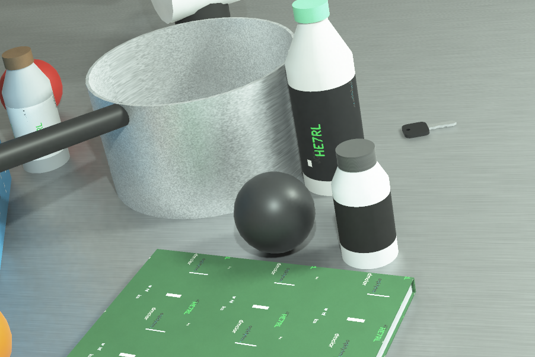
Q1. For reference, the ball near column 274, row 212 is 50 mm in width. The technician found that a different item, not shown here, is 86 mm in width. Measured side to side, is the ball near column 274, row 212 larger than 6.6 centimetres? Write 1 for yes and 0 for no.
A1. 0

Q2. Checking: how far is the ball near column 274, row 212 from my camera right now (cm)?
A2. approximately 64.5 centimetres

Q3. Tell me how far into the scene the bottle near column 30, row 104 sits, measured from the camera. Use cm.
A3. approximately 82.1 centimetres

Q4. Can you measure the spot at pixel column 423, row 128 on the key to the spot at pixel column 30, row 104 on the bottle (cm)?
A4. approximately 29.7 centimetres

